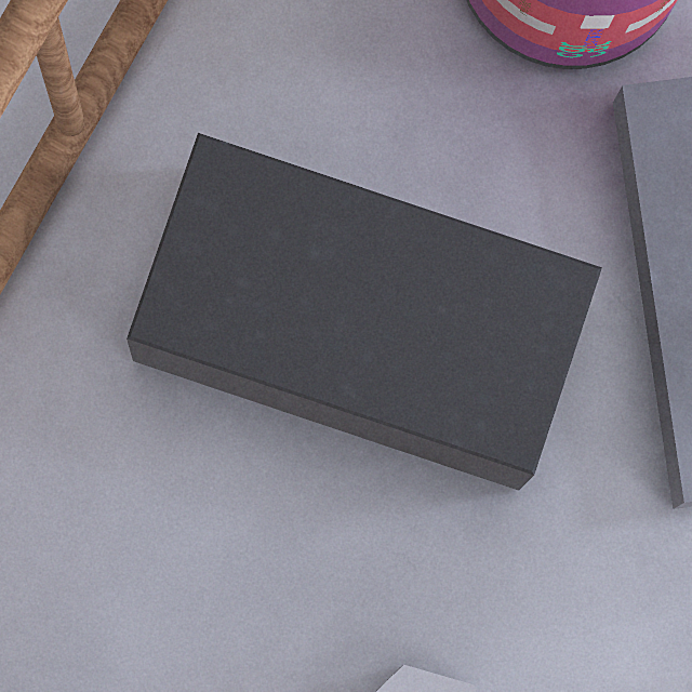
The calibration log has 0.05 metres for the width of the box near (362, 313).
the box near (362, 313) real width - 0.05 metres
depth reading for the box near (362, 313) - 0.63 metres
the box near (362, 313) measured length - 0.09 metres
